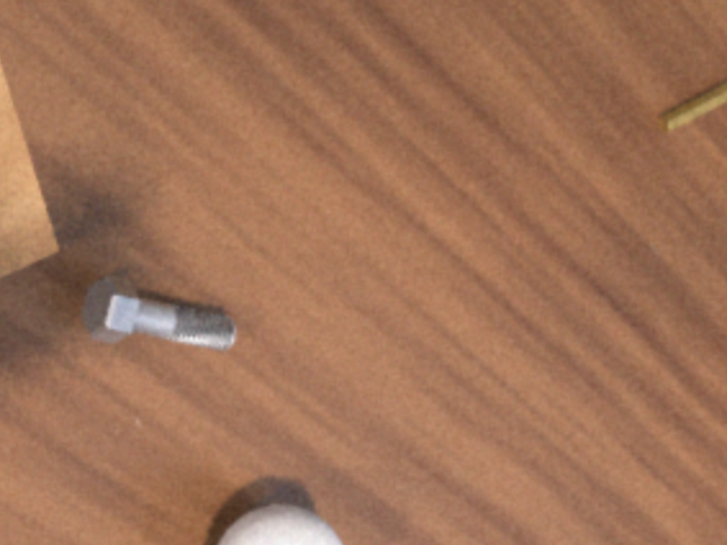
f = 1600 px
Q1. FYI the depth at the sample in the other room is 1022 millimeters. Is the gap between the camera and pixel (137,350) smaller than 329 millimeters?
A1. Yes.

